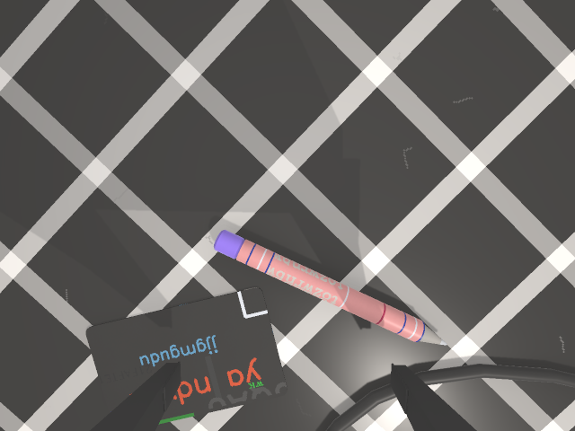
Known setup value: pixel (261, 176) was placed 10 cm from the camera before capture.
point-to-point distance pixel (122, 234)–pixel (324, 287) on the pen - 7.1 cm.
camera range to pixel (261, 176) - 10 cm.
